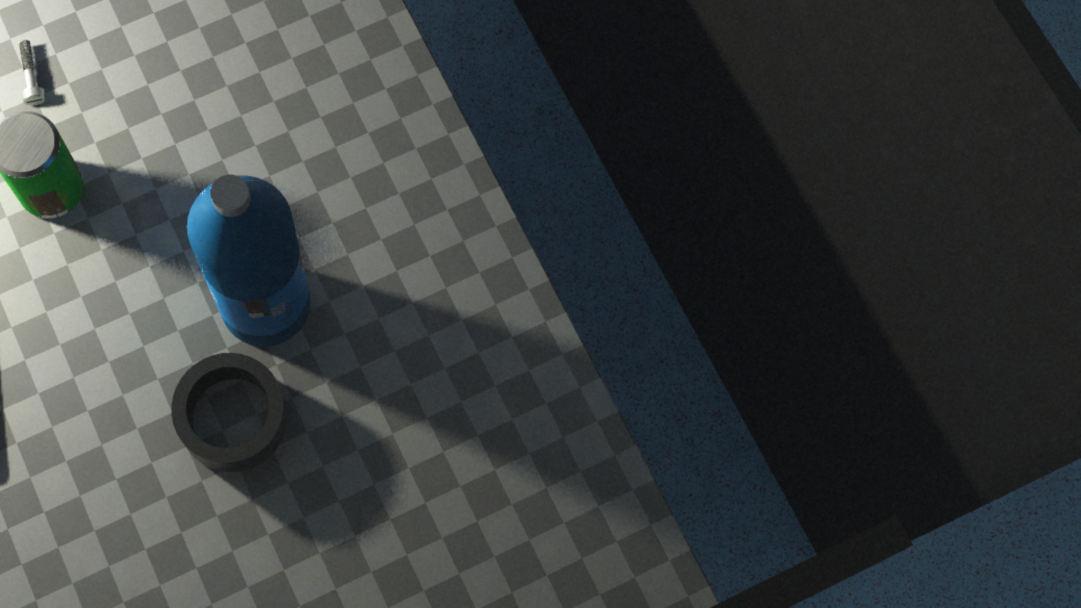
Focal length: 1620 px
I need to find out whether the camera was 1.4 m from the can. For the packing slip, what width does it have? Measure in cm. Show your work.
Depth ≈ 149.3 cm
Edges: (7, 182), (67, 146)
Size in pixels = √((67 - 7)² + (182 - 146)²) = 70 px
True size = depth × size in pixels / focal length = 149.3 × 70 / 1620 = 6.5 cm
